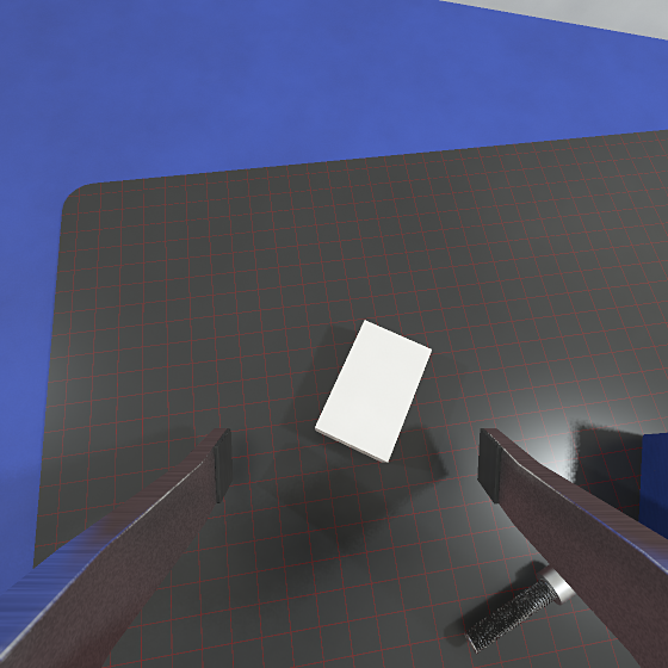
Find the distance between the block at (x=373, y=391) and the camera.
Roughly 16.7 cm from the viewpoint.
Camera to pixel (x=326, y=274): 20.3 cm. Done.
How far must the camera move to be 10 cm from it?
That would be 10.3 cm.
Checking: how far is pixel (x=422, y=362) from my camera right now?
17.2 cm from the camera.
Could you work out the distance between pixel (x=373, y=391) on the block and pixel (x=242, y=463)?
Straight line: 6.7 cm.
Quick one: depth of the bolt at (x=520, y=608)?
15 cm from the camera.
